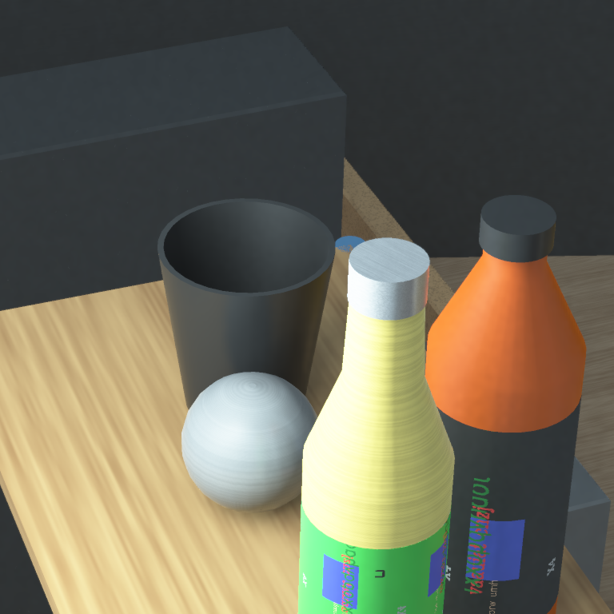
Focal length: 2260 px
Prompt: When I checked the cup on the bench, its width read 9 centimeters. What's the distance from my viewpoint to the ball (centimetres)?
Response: 120.5

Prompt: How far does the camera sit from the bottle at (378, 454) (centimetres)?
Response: 100.5

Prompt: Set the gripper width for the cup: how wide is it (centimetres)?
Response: 9

